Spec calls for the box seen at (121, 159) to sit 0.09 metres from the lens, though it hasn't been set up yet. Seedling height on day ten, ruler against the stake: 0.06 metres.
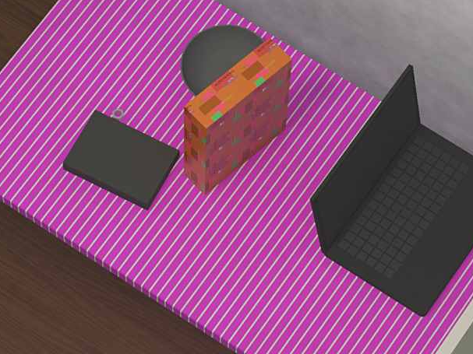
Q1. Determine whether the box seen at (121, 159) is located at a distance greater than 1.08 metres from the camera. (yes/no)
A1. Yes.

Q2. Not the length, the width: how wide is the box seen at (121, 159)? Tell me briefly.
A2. roughly 0.18 metres

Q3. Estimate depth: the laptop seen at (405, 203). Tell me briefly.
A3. The camera is 4.07 metres from the laptop seen at (405, 203).

